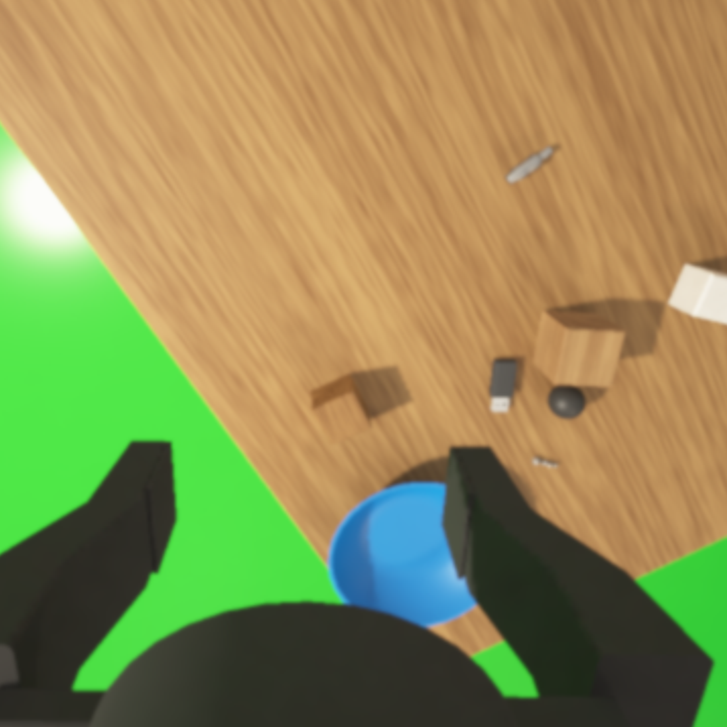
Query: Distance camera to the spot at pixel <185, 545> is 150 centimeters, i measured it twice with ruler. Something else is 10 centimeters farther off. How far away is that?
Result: 160 centimeters
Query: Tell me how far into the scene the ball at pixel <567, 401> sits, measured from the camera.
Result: 43.5 centimeters
